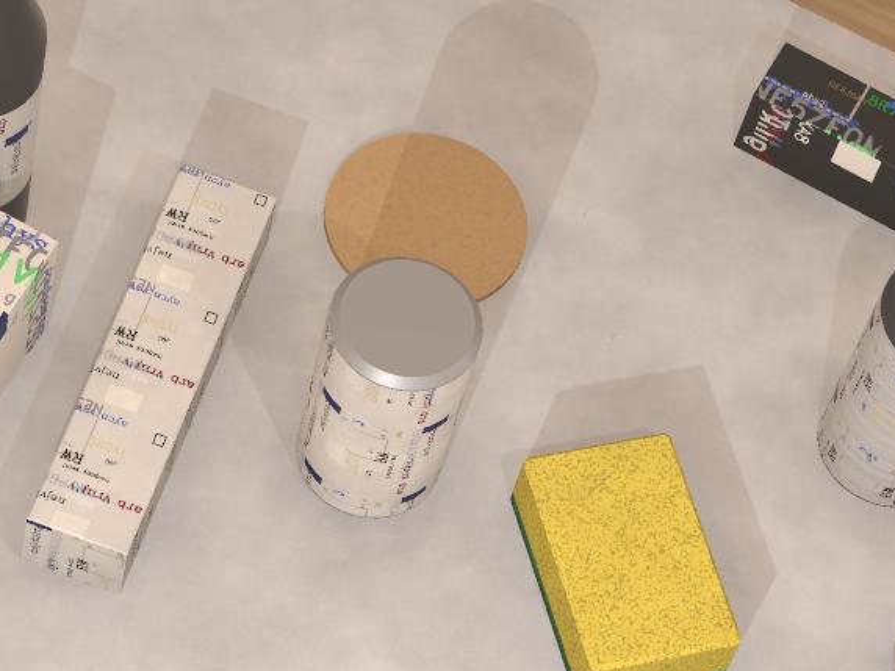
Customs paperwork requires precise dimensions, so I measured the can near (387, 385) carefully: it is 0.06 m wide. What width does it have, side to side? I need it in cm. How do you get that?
True size = 6.0 cm (given)
Answer: 6.0 cm
